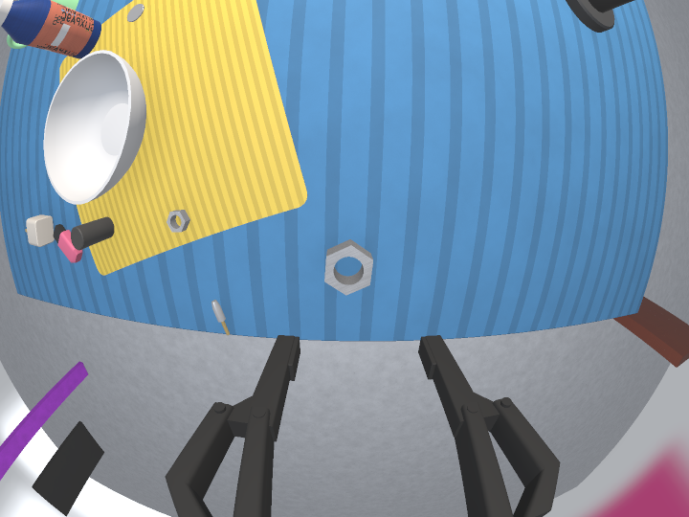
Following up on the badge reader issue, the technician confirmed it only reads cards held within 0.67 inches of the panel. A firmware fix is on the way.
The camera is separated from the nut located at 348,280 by 9 inches.
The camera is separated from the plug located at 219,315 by 10 inches.
